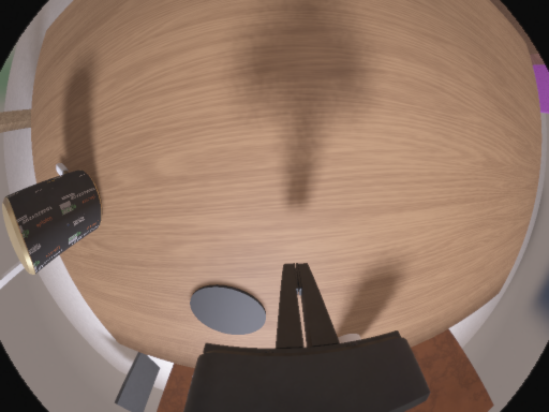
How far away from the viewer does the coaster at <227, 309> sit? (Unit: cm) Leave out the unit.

18.2

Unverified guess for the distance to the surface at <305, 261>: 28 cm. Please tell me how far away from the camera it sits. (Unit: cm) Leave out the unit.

16.4

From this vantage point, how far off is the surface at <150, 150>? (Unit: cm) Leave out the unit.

13.2

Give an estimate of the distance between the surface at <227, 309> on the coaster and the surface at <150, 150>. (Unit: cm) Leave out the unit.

17.5

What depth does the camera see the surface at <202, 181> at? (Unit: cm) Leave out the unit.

14.1

